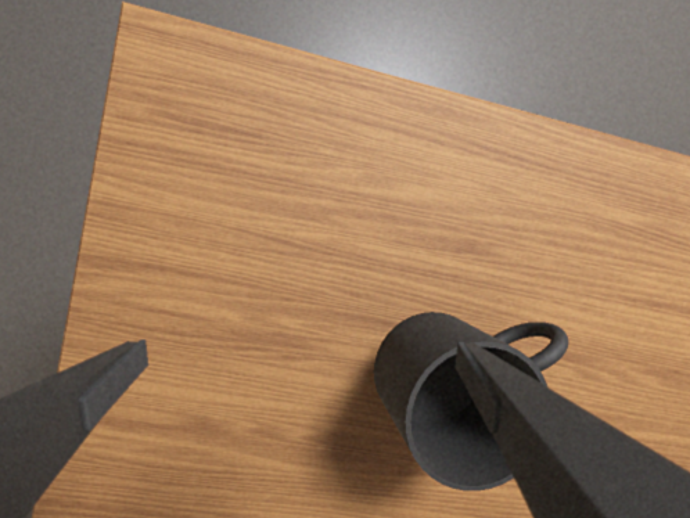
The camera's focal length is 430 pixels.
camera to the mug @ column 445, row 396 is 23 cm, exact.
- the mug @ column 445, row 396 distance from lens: 23 cm
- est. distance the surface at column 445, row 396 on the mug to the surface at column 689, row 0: 111.6 cm
